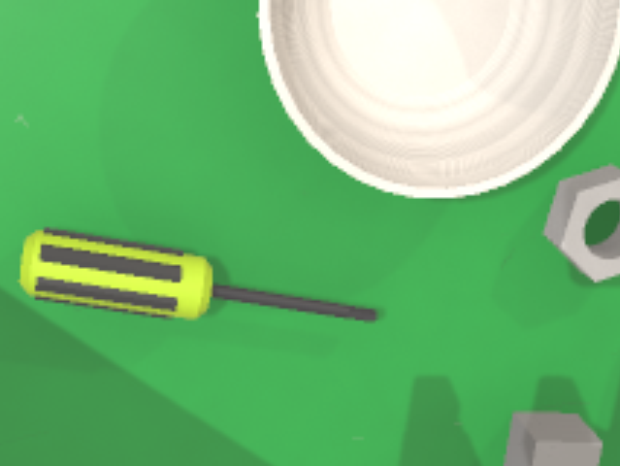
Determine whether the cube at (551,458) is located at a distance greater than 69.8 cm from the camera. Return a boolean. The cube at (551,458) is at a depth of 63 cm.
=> false
